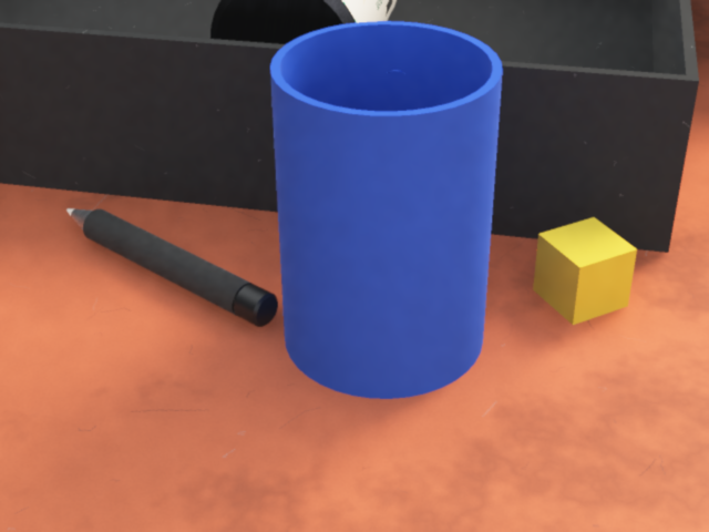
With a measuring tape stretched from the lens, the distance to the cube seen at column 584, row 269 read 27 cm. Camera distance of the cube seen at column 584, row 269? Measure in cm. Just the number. 27
